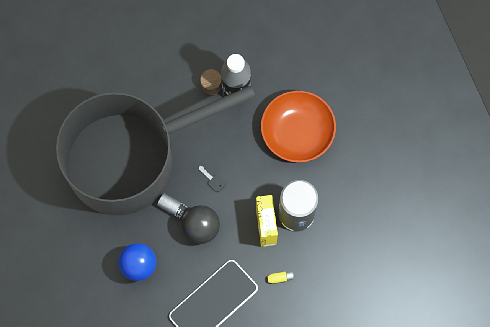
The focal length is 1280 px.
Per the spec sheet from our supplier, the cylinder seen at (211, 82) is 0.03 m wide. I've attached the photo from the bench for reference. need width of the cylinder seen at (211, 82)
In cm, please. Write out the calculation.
Real size: about 3.0 cm (given)
No estimate is needed, so the answer is 3.0 cm.
